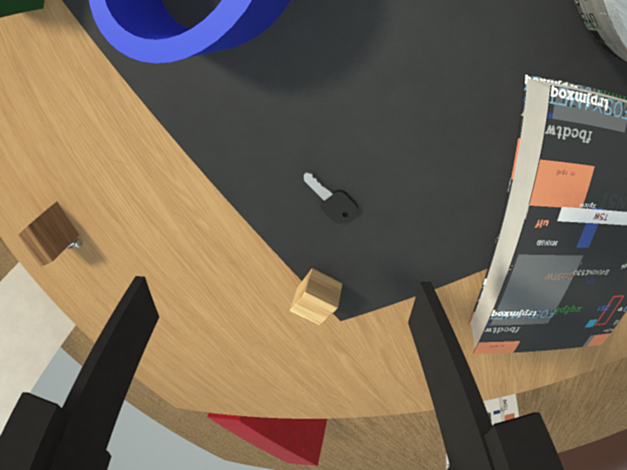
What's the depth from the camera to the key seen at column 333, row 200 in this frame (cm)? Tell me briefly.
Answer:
Roughly 19.3 cm from the viewpoint.
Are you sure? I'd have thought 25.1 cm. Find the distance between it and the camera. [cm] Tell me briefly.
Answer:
19.3 cm from the camera.
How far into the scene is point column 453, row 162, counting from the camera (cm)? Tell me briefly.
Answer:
Roughly 16.5 cm.
